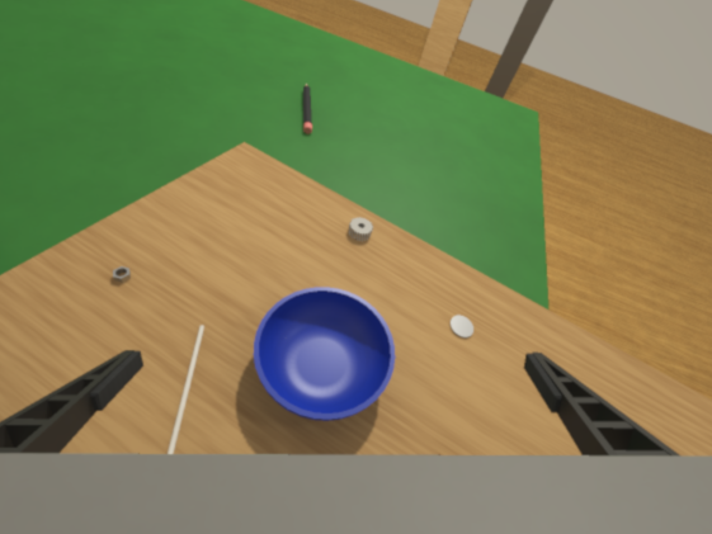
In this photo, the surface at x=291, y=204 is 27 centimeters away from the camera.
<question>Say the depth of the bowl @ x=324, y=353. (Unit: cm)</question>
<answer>20 centimeters</answer>
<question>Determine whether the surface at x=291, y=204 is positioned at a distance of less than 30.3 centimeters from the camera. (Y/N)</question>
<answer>Y</answer>
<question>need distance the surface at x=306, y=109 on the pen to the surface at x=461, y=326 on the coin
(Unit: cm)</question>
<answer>24.9 centimeters</answer>
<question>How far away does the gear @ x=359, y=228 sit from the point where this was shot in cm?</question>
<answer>25.8 centimeters</answer>
